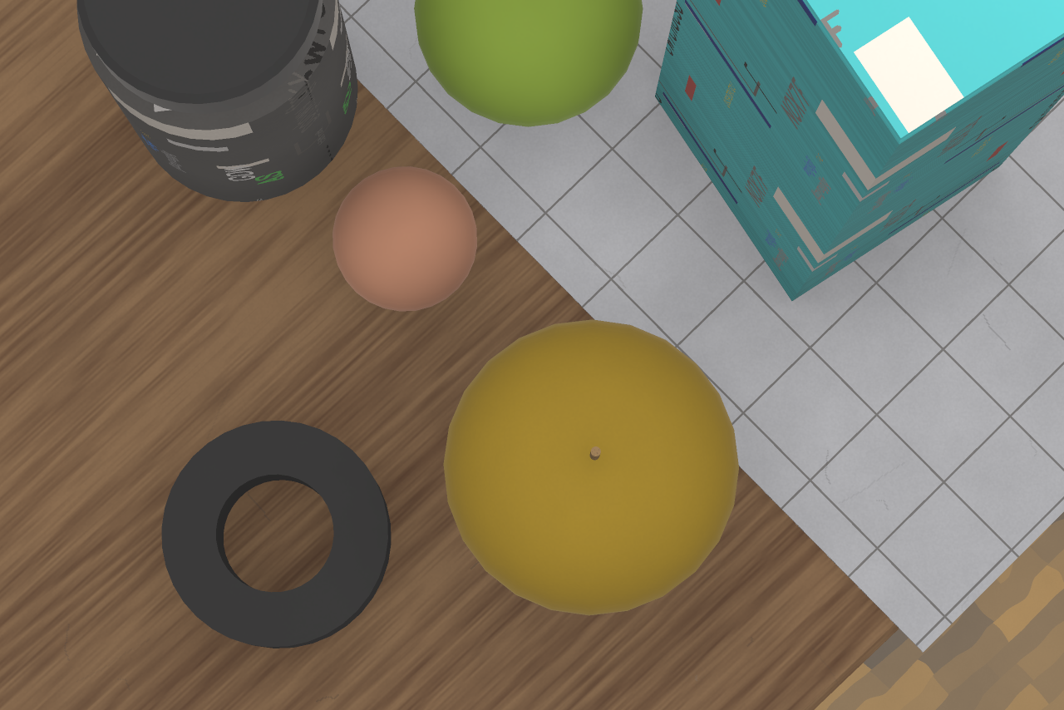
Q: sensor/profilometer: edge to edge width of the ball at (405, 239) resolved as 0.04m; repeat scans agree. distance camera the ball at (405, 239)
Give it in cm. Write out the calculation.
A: True size = 4.0 cm (your figure)
Opposite edges: (336, 257), (474, 219)
Size in pixels = √((474 - 336)² + (257 - 219)²) = 143 px
Focal length ≈ 2750 px
Depth = focal length · true size / size in pixels = 2750 · 4.0 / 143 = 76.9 cm
